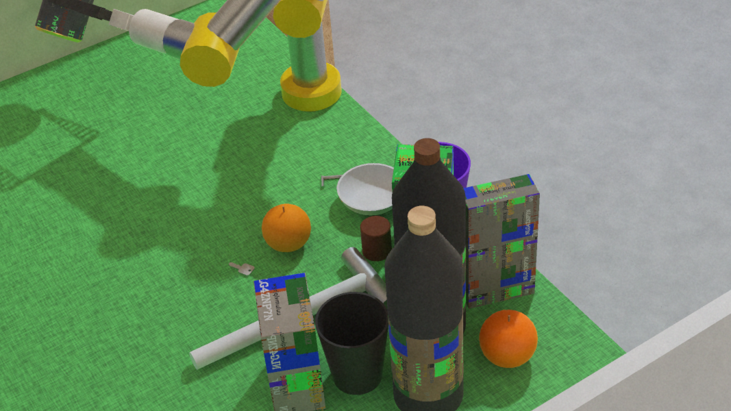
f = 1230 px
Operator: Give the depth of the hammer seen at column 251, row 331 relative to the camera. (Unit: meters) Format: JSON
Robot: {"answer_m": 1.6}
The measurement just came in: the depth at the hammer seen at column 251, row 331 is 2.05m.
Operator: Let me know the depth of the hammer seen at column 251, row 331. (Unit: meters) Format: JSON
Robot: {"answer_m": 2.05}
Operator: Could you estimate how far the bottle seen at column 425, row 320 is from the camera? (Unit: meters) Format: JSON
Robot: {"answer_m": 1.77}
